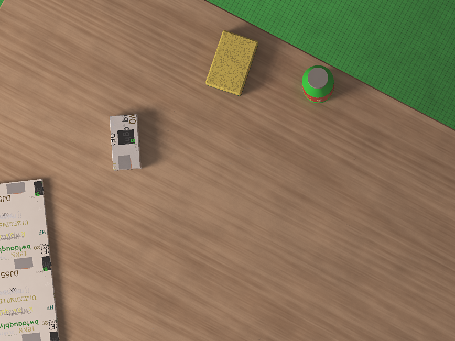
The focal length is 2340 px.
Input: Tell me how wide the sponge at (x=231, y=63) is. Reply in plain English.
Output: Around 0.06 metres across.
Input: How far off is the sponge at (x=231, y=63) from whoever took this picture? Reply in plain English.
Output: Around 3.52 metres.
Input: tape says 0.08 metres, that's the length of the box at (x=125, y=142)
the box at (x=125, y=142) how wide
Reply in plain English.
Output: 0.04 metres
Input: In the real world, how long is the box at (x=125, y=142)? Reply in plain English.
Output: 0.08 metres.
